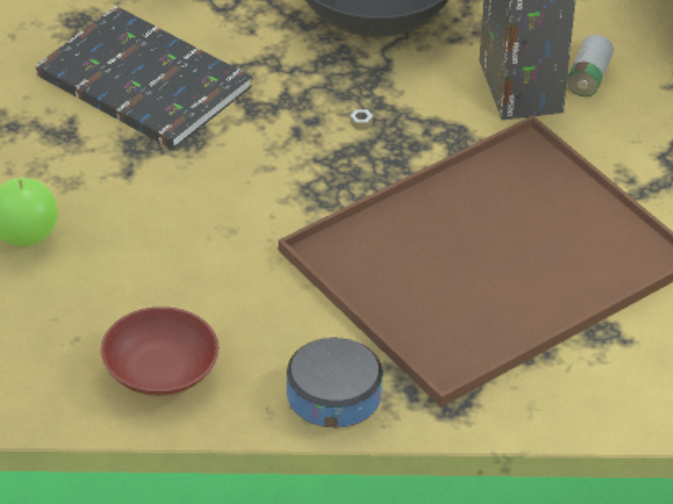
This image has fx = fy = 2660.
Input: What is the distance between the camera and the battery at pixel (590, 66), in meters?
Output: 2.66 metres, roughly.
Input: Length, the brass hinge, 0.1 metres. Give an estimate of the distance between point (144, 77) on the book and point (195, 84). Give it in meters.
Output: Looks like 0.05 metres.
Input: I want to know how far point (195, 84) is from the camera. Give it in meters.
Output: It's roughly 2.66 metres from the lens.
